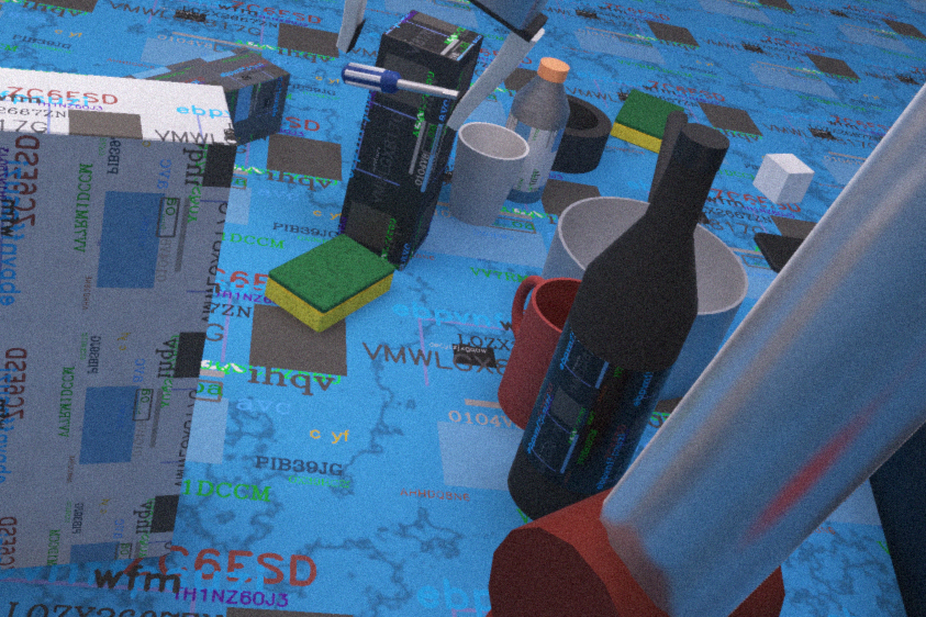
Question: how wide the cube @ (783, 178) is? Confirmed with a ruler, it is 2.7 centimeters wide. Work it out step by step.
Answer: True span ≈ 2.7 cm, as given
Answer: 2.7 cm
